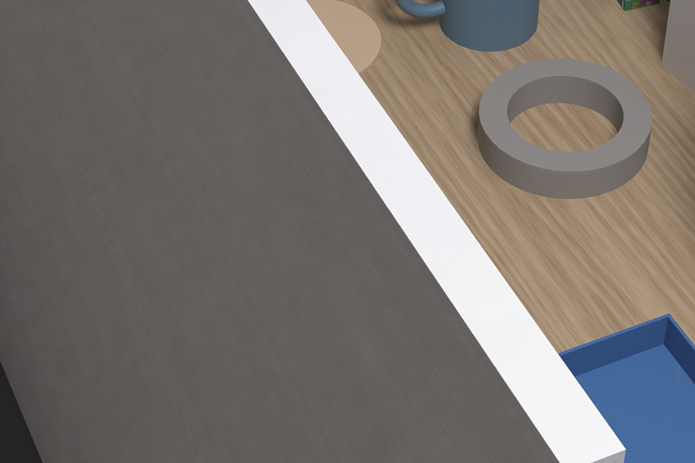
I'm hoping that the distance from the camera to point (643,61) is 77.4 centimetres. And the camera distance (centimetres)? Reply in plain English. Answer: In camera coordinates, point (643,61) has a depth of 126.1 centimetres.
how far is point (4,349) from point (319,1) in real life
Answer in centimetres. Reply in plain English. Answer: Measured point to point, point (319,1) and point (4,349) are 88.2 centimetres apart.
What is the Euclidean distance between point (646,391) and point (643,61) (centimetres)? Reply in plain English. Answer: Taking depth into account, point (646,391) and point (643,61) are 30.4 centimetres apart.
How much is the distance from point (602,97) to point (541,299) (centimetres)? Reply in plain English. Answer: As the crow flies, point (602,97) to point (541,299) is 17.8 centimetres.
